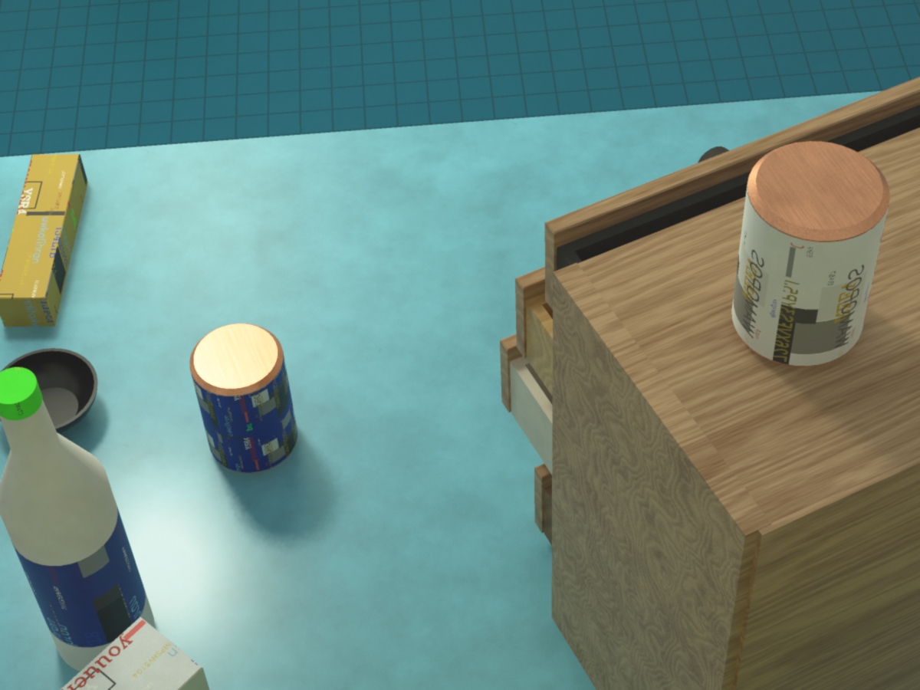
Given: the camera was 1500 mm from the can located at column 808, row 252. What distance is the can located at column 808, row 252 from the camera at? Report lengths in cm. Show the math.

Distance ≈ 150.0 cm (from the question)
Answer: 150.0 cm
